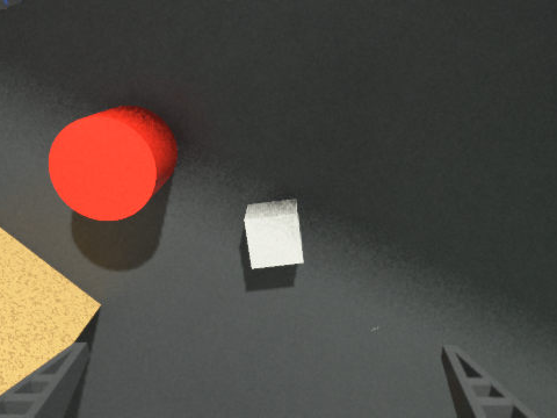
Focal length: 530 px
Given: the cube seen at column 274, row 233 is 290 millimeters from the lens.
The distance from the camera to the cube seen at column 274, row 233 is 290 millimeters.
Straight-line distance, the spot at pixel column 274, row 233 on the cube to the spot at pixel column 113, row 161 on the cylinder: 92 millimeters.
